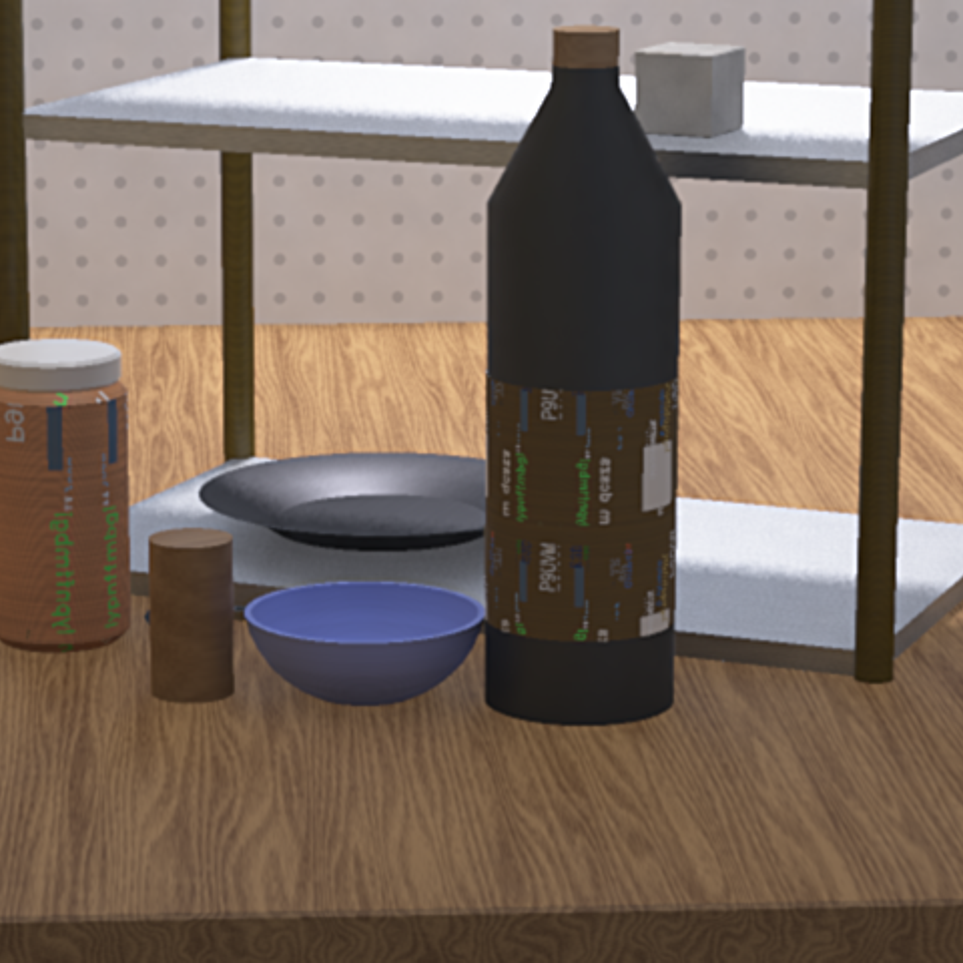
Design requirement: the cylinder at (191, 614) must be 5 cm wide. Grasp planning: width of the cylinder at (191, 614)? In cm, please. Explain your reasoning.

Depth: about 174.9 cm
Edges: (151, 616), (231, 614)
Apparent span = sqrt((231 - 151)^2 + (616 - 614)^2) = 80 px
Focal length: about 3780 px
True span = depth * apparent span / focal length = 174.9 * 80 / 3780 = 3.7 cm
